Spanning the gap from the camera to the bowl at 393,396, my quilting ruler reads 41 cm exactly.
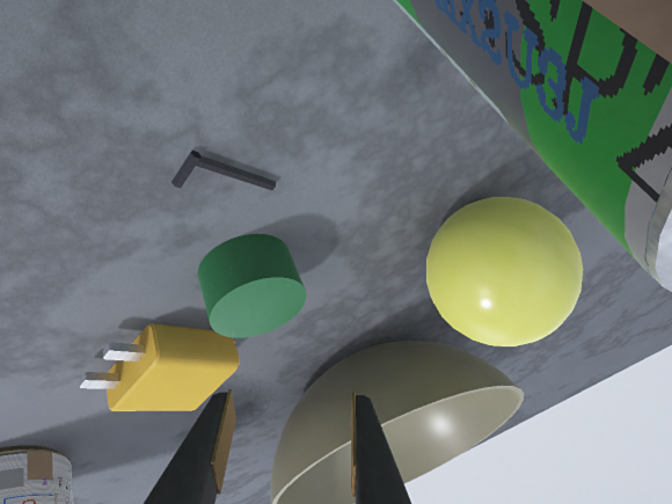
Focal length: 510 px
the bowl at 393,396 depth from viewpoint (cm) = 41
